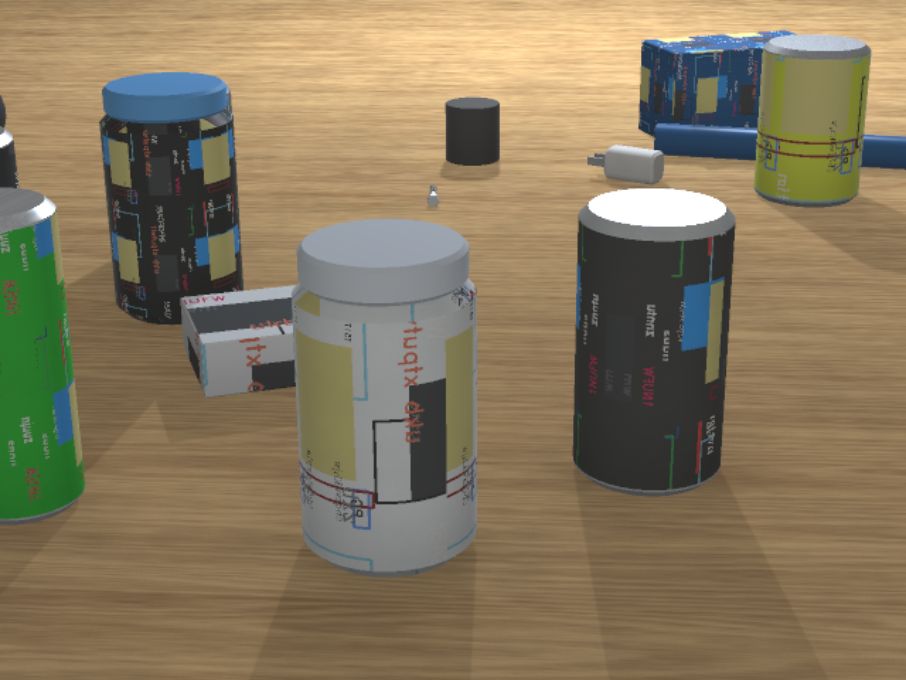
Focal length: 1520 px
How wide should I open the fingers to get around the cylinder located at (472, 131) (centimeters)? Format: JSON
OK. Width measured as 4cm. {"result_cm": 4}
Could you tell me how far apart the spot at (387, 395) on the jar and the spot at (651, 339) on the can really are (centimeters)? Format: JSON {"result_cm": 12.5}
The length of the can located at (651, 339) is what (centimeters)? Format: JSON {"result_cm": 13}
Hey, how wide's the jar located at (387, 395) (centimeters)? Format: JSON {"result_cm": 6.8}
